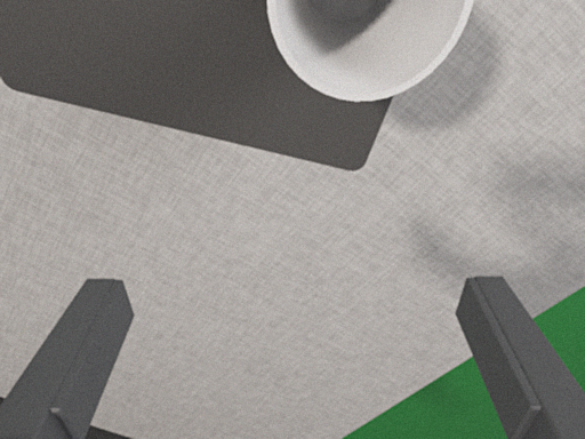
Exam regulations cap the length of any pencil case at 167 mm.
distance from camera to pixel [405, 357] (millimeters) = 436
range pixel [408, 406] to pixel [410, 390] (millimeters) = 1871
